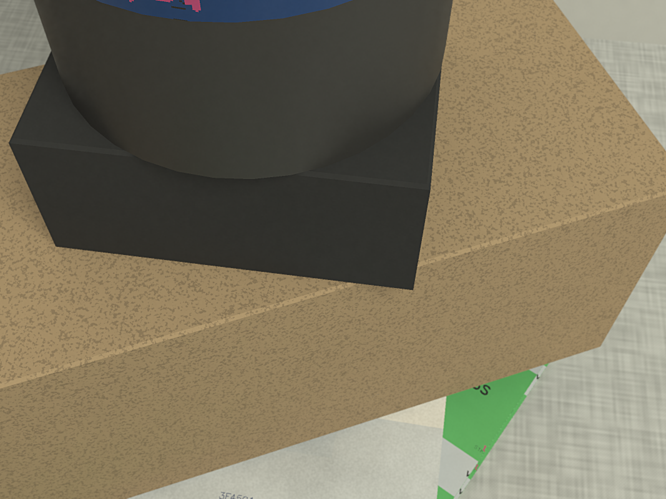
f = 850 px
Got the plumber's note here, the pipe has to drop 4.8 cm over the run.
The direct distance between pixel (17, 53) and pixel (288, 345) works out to 28 cm.
